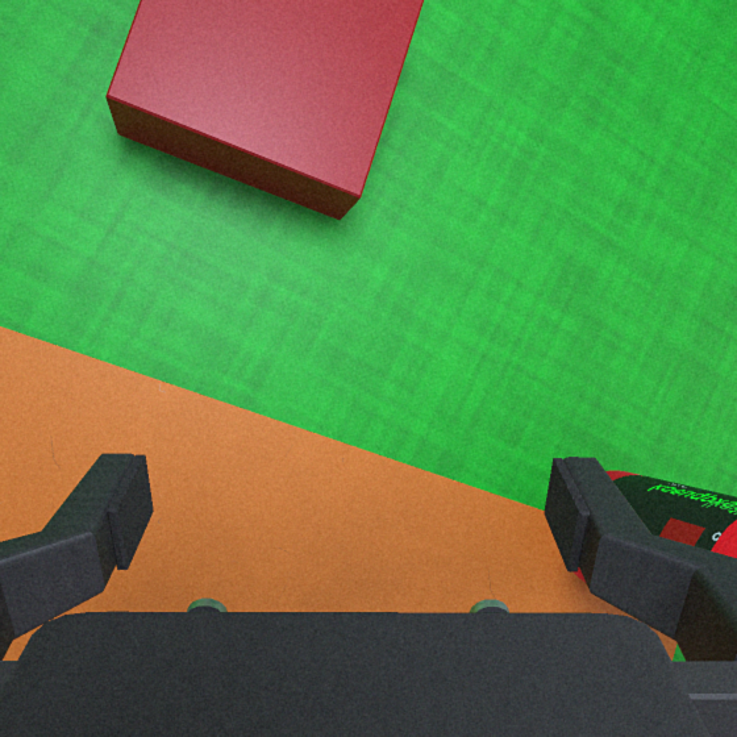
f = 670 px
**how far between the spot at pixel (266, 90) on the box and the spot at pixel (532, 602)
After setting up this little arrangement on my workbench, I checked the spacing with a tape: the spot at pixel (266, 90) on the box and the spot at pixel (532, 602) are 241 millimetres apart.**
241 millimetres, as you mentioned.

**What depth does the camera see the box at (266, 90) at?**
The camera is 236 millimetres from the box at (266, 90).

